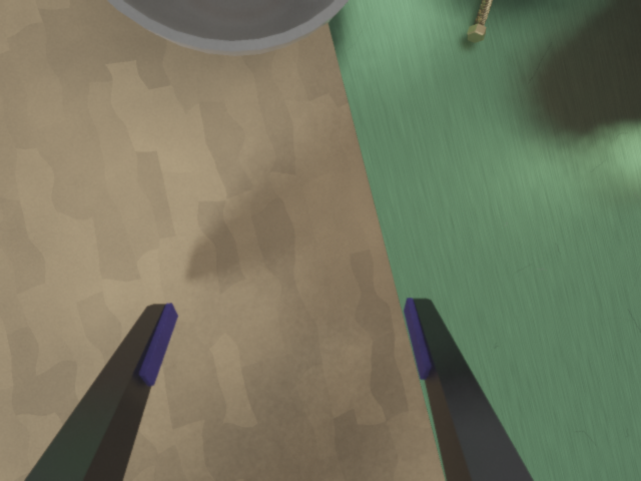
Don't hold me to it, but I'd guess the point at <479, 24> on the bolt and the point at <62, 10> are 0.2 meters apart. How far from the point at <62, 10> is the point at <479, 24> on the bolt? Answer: 0.154 meters
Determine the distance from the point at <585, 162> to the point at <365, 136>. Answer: 0.095 meters
